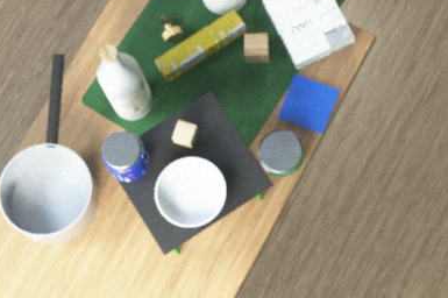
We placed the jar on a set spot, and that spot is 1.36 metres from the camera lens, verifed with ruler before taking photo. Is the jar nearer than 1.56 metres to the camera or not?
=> Yes.
